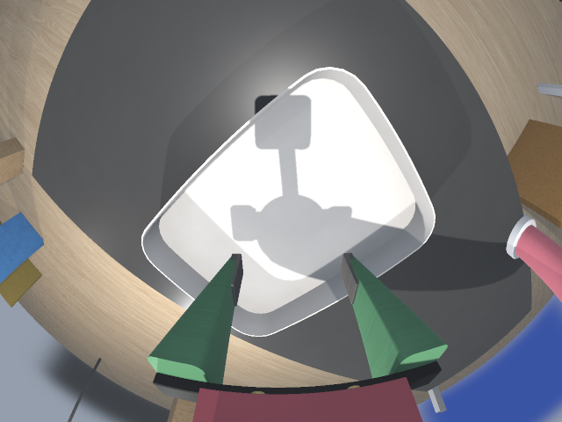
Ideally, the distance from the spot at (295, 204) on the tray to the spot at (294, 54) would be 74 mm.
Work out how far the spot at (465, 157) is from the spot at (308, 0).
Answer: 268 mm.
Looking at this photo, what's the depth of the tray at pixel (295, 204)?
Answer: 252 mm.
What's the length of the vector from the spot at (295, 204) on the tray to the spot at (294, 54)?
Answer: 162 mm.
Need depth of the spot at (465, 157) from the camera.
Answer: 223 mm.
